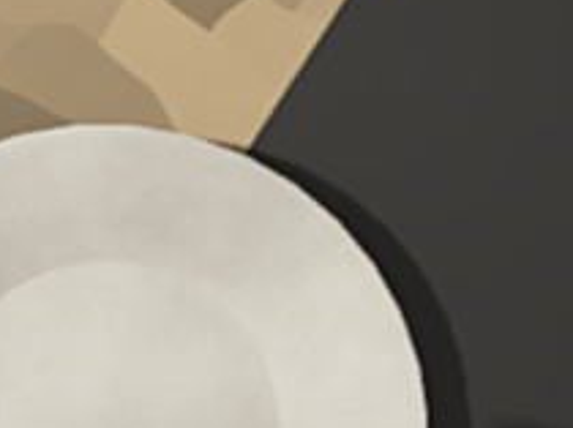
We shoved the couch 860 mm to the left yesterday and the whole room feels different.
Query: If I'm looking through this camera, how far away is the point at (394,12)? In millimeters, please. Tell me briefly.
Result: The camera is 319 mm from the point at (394,12).
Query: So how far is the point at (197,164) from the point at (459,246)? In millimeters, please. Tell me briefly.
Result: Estimated: 75 mm.
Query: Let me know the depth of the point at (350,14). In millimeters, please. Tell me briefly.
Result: It's about 318 mm away.
